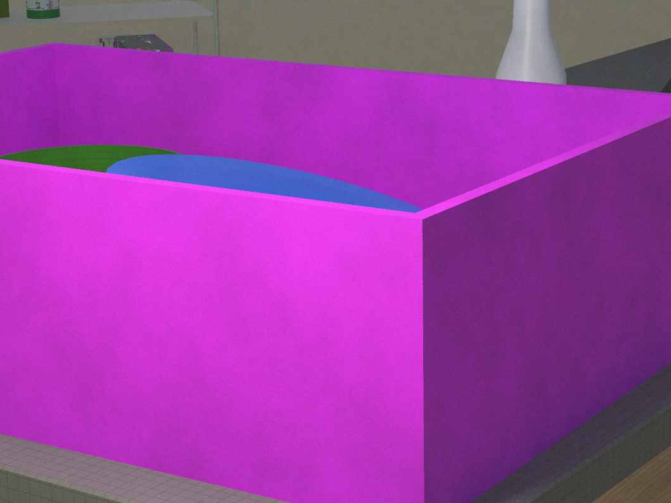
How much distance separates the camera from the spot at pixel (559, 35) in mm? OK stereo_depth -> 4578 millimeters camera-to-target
4578 millimeters
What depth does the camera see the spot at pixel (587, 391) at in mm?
1296 millimeters
